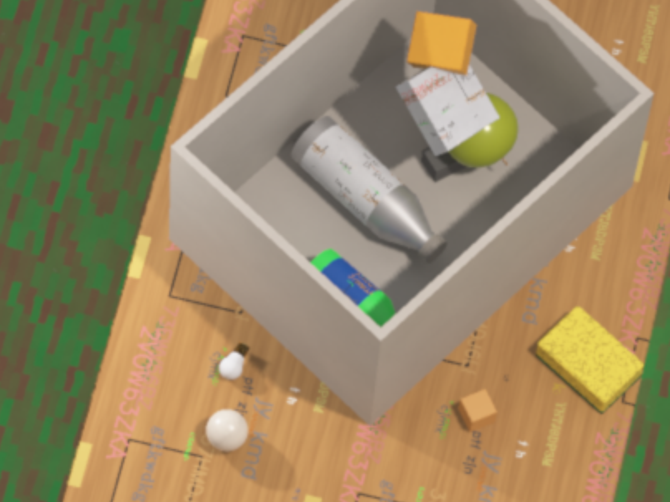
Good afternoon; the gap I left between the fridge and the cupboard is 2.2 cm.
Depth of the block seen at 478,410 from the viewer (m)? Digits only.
4.59

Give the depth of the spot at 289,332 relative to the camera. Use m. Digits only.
4.6

